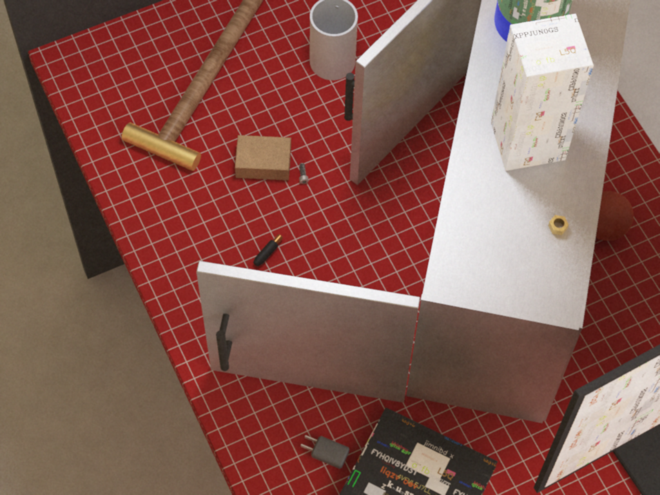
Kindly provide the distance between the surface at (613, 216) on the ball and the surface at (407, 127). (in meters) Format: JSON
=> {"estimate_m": 0.31}
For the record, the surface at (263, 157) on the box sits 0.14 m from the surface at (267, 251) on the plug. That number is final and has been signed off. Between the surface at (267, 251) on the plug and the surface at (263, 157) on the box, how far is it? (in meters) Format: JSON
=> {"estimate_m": 0.14}
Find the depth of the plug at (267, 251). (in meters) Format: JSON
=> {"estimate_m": 2.1}
